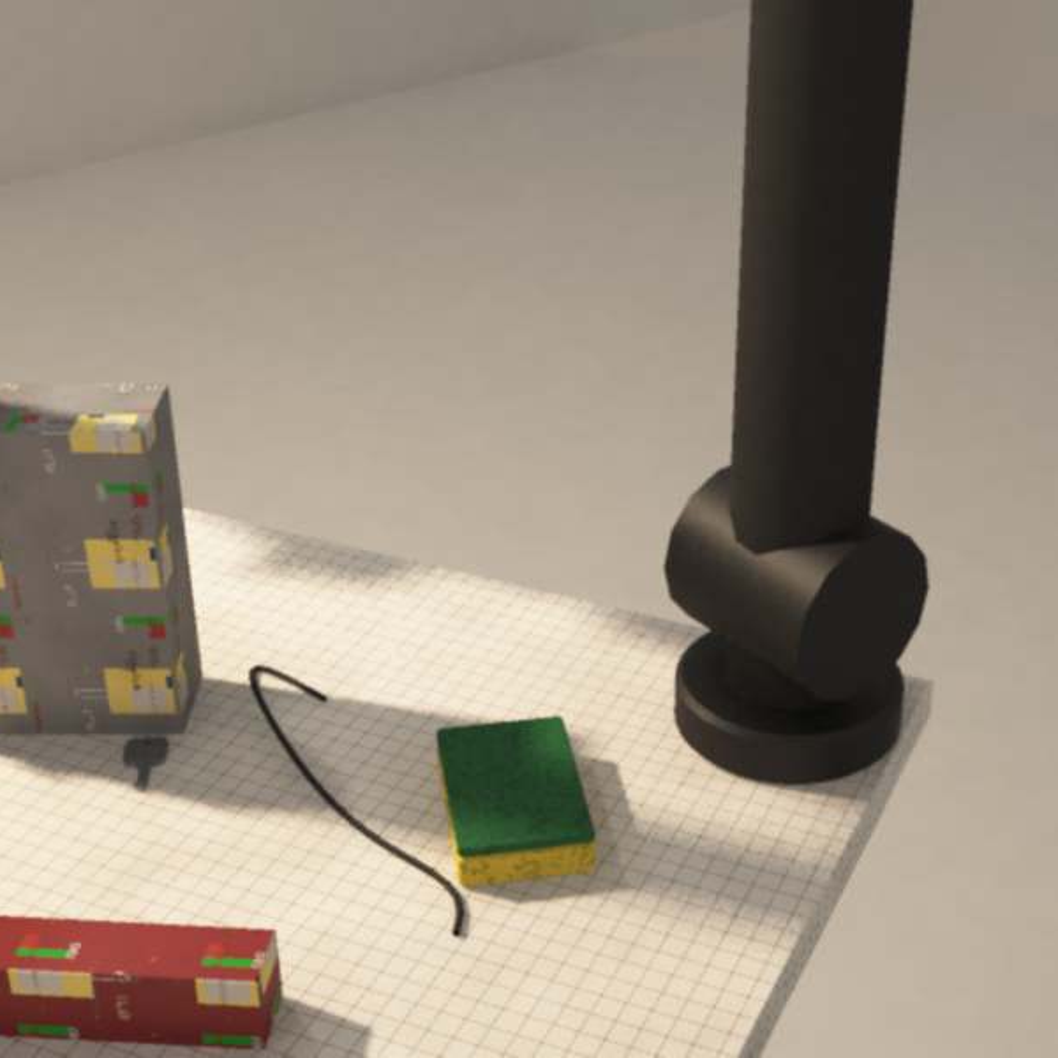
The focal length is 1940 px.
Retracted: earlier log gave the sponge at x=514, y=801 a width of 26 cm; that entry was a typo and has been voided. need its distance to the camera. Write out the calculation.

Real size ~ 7.5 cm
Edges: (447, 808), (583, 791)
Size in the image = sqrt((583 - 447)**2 + (808 - 791)**2) = 137 px
Depth = focal length * real size / size in the image = 1940 * 7.5 / 137 = 106.2 cm
